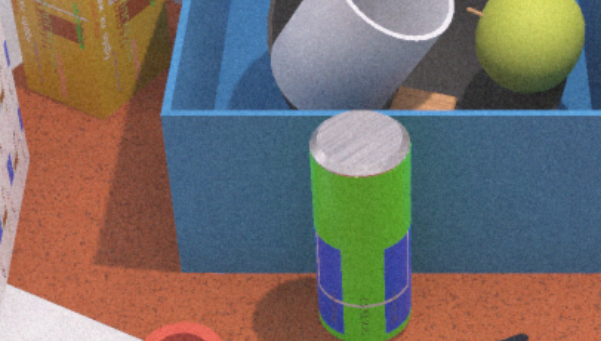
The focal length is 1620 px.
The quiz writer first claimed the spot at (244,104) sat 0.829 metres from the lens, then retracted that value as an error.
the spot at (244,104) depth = 1.083 metres.
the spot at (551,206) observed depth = 0.918 metres.
